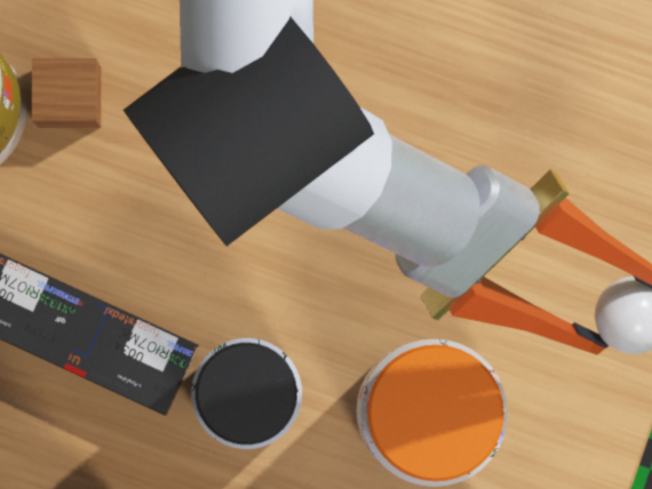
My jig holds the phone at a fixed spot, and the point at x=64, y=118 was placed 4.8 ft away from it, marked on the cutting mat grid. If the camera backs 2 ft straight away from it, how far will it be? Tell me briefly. It works out to 6.8 ft.
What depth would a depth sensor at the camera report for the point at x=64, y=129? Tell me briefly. That's 4.9 ft.
